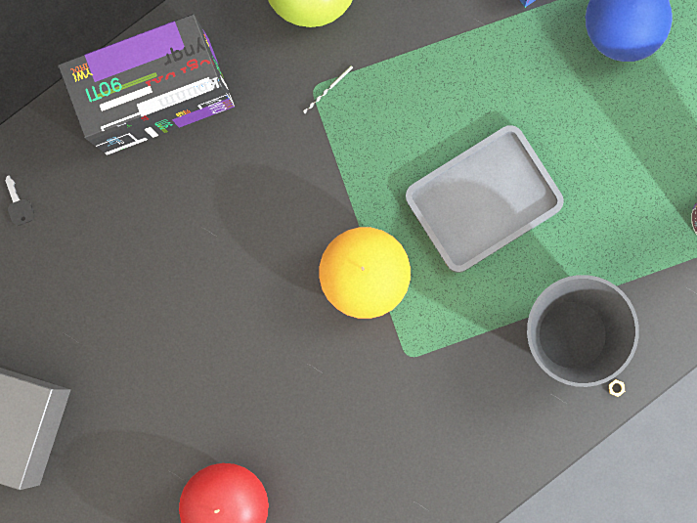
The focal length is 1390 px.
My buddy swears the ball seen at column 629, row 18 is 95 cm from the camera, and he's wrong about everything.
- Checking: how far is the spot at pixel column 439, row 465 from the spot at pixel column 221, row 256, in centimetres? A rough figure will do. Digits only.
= 26
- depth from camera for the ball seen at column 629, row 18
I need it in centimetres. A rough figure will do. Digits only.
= 116
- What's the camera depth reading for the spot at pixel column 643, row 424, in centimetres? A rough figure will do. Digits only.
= 185
